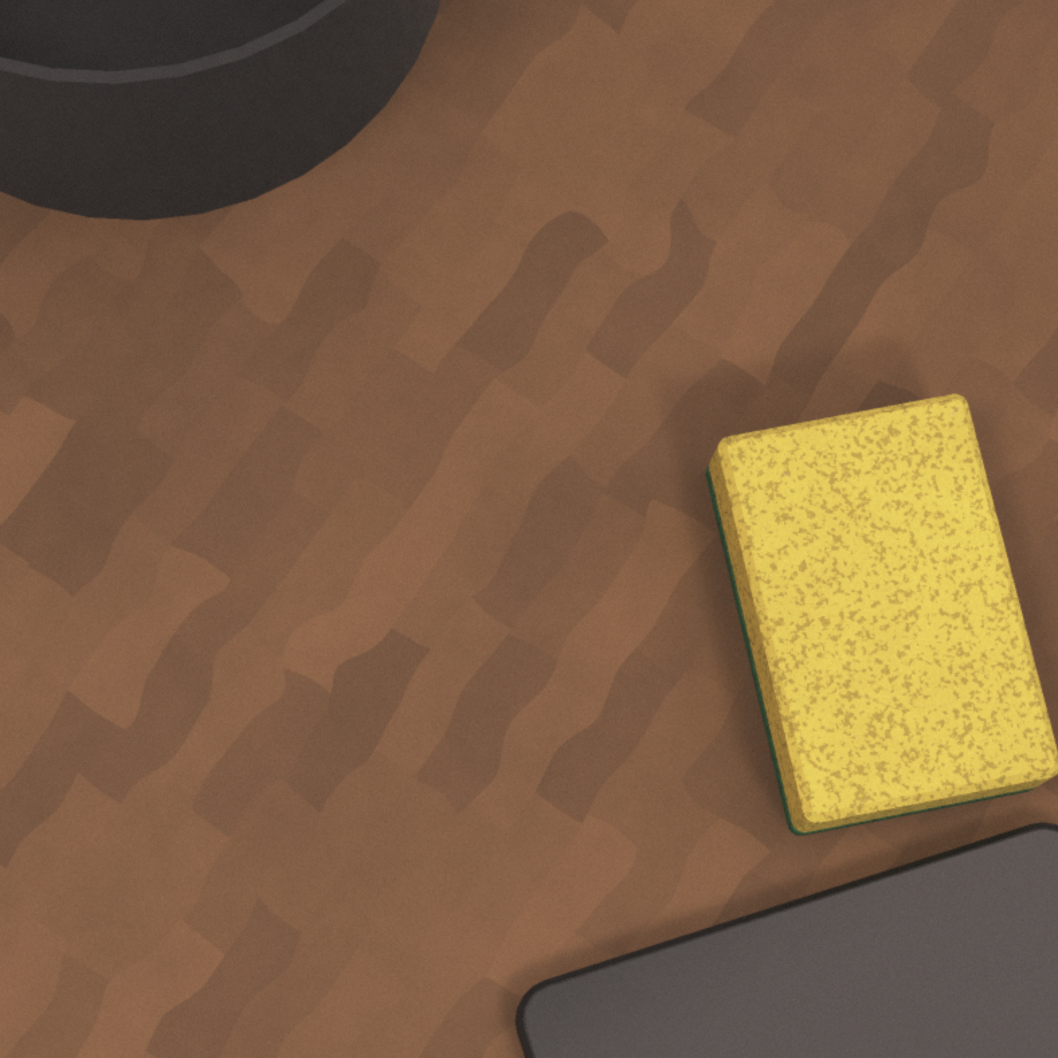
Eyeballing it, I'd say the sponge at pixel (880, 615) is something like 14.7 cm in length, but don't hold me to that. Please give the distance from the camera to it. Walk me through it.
True size ≈ 9.7 cm
Edges: (835, 417), (927, 810)
Apparent size = sqrt((927 - 835)^2 + (810 - 417)^2) = 404 px
Focal length ≈ 2750 px
Depth = focal length * true size / apparent size = 2750 * 9.7 / 404 = 66.0 cm
